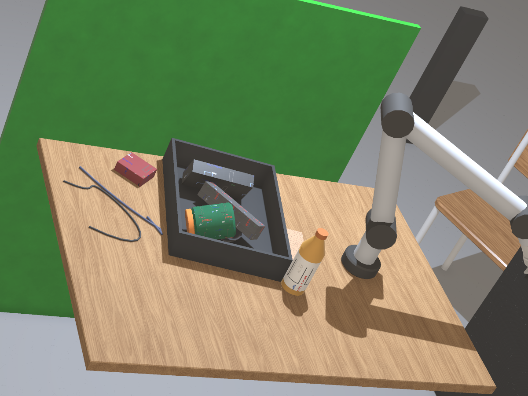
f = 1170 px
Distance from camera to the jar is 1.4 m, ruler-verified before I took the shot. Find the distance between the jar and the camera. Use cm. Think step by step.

Depth ≈ 140.0 cm, as given
So the depth is 140.0 cm.
